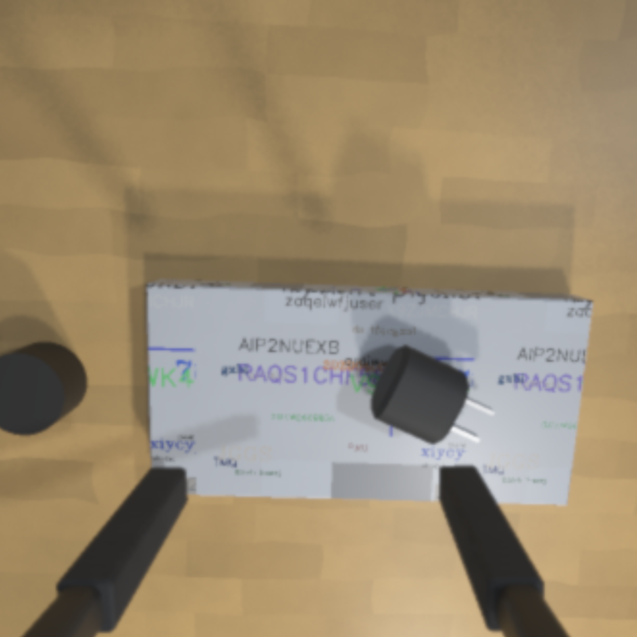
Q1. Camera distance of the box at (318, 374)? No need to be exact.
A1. Approximately 22 cm.

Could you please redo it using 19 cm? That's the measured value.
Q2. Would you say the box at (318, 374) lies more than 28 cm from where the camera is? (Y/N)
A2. N.

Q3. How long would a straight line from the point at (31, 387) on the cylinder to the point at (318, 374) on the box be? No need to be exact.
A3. Approximately 11 cm.

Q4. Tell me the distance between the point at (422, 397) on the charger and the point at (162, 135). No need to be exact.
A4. Approximately 14 cm.

